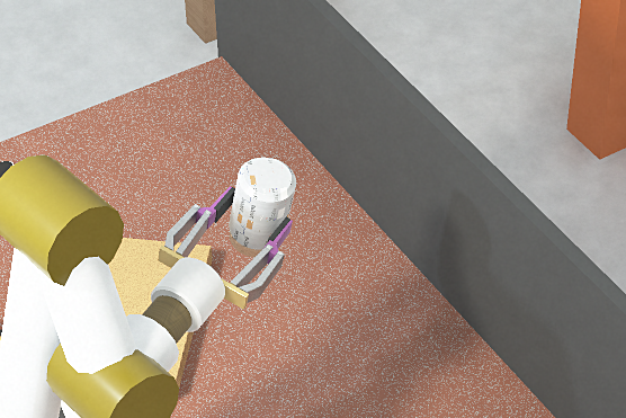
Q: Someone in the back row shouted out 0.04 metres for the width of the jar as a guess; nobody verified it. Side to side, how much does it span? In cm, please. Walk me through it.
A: Depth ≈ 203.2 cm
Endpoints: (233, 202), (289, 213)
Size in the image = √((289 − 233)² + (213 − 202)²) = 57 px
Focal length ≈ 1830 px
Physical size = depth × size in the image / focal length = 203.2 × 57 / 1830 = 6.3 cm
